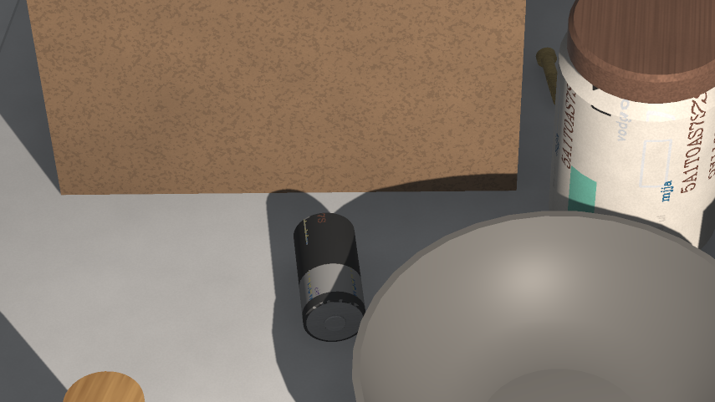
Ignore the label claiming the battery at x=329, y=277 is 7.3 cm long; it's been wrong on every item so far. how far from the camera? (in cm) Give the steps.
Physical size: about 5.6 cm
Endpoints: (322, 213), (336, 341)
Size in pixels = sqrt((336 - 322)^2 + (341 - 213)^2) = 129 px
Focal length: about 2140 px
Depth = focal length * physical size / size in pixels = 2140 * 5.6 / 129 = 92.9 cm
